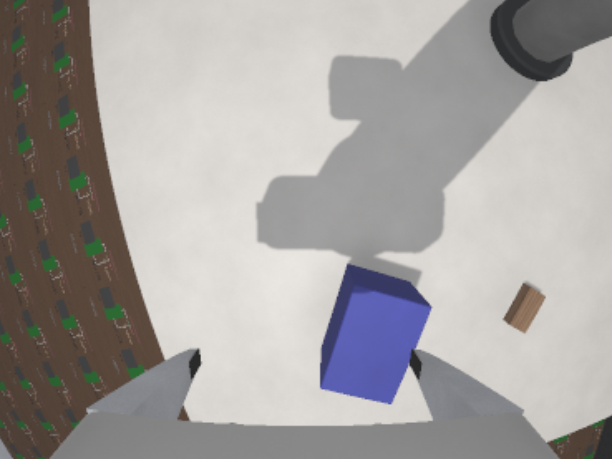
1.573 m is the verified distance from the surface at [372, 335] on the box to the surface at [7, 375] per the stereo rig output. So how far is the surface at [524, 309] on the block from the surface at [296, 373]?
0.183 m
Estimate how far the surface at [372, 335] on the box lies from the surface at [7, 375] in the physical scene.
1.573 m
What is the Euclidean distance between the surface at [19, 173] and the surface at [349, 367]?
1.221 m
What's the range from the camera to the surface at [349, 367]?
0.188 m
